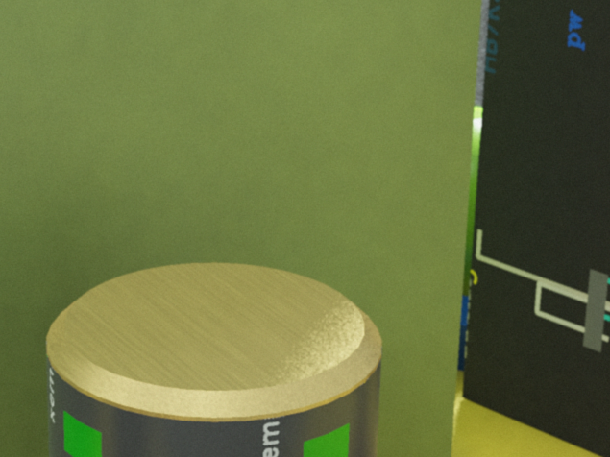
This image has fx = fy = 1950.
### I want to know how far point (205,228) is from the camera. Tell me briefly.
Close to 51 centimetres.

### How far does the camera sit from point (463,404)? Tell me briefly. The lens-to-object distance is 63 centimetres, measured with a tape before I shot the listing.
The stated value is 63 centimetres.

